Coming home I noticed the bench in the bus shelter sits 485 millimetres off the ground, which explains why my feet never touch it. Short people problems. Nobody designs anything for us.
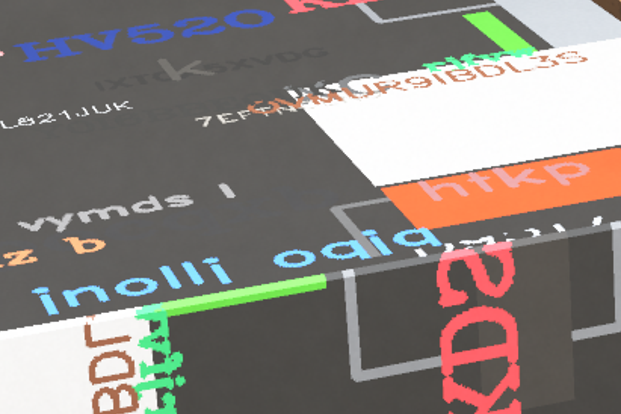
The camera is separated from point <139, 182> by 424 millimetres.
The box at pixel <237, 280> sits 385 millimetres from the camera.
